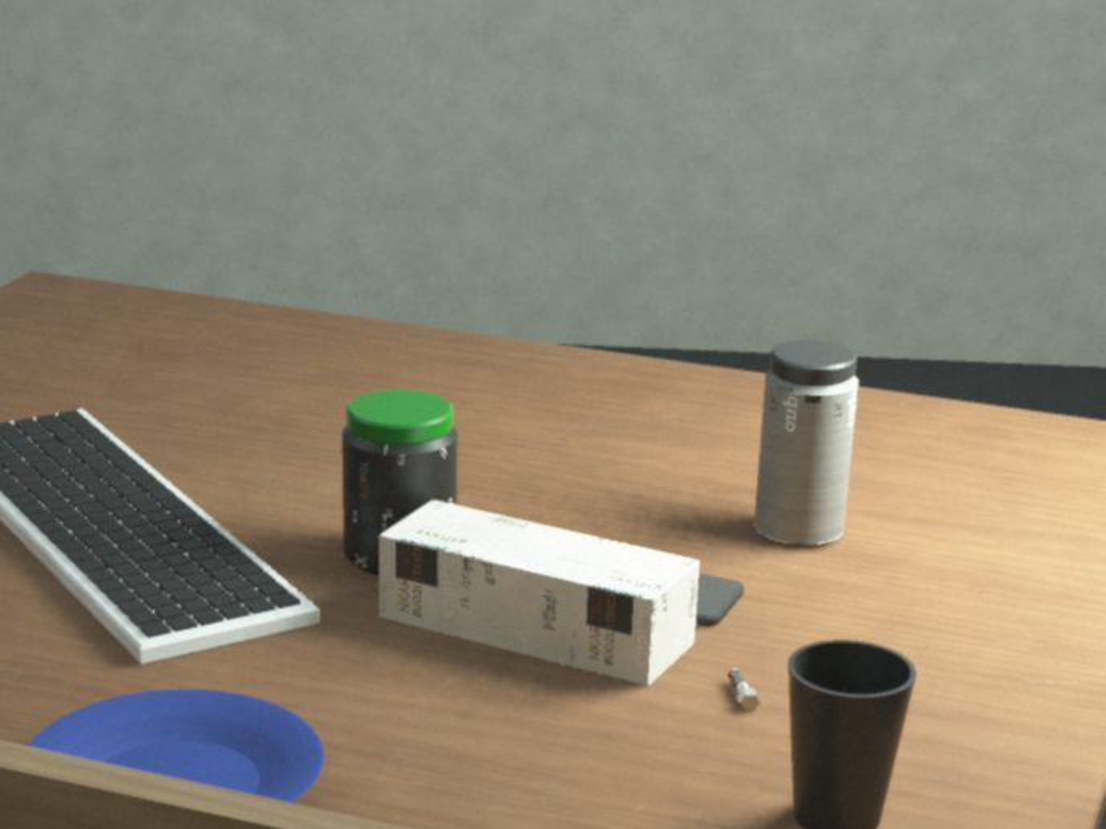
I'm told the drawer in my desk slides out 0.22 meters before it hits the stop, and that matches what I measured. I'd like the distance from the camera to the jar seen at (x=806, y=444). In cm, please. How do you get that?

Real size ≈ 6.5 cm
Edges: (760, 440), (850, 448)
Apparent size = √((850 − 760)² + (448 − 440)²) = 90 px
Focal length ≈ 2280 px
Depth = focal length × real size / apparent size = 2280 × 6.5 / 90 = 164.7 cm
